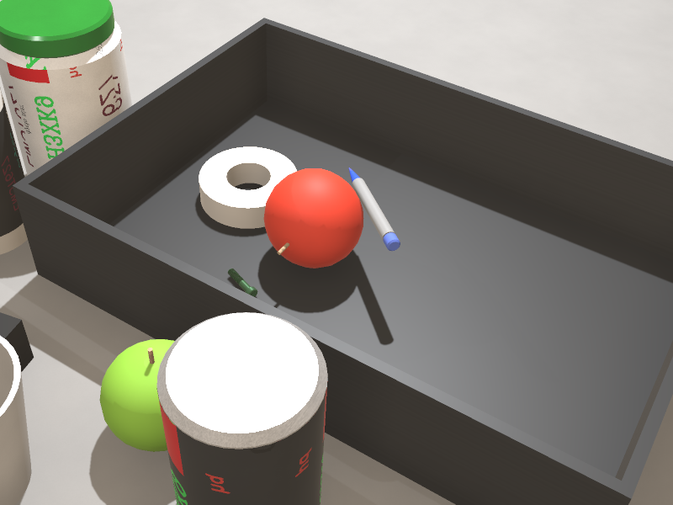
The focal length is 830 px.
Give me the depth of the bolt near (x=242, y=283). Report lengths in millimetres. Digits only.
536

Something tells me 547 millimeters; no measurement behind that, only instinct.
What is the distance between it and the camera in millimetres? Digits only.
536

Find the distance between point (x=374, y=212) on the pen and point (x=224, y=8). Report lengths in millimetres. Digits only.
400

